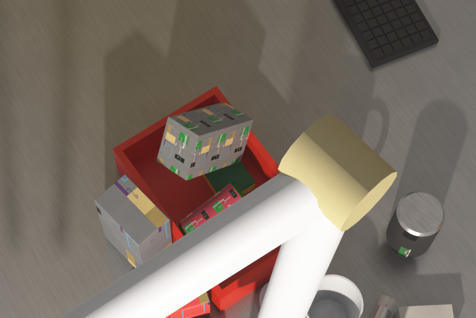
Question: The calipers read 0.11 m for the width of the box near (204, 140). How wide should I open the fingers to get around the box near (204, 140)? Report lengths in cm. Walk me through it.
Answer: True size = 11.0 cm (your figure)
Answer: 11.0 cm
